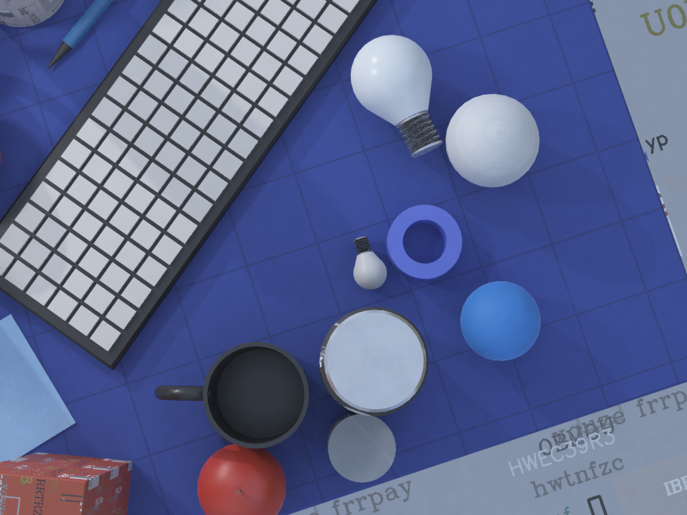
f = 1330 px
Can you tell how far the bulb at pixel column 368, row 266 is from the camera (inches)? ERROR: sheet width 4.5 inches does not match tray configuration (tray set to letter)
37.8 inches.
